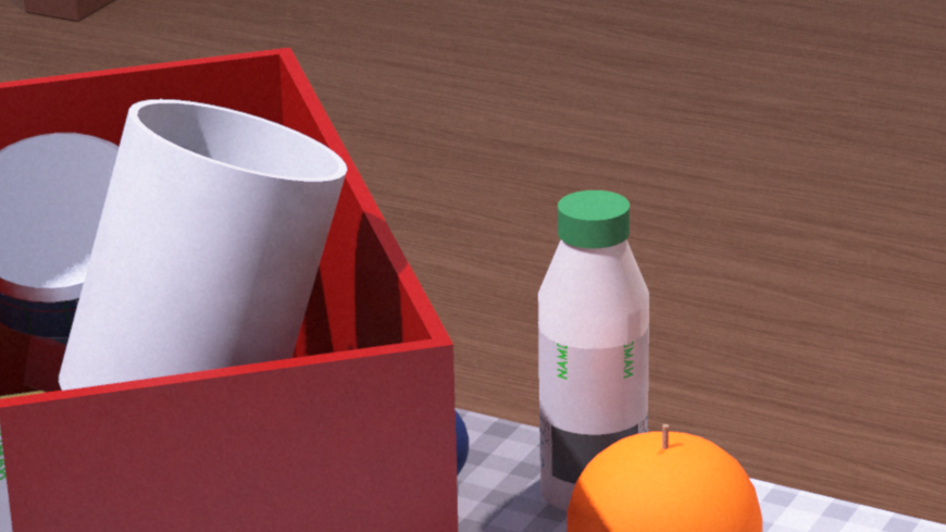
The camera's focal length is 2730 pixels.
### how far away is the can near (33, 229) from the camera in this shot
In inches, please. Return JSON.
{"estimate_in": 43.6}

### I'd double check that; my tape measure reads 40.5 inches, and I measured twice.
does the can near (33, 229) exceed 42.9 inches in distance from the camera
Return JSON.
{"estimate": false}

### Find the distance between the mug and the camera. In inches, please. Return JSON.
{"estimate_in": 35.8}

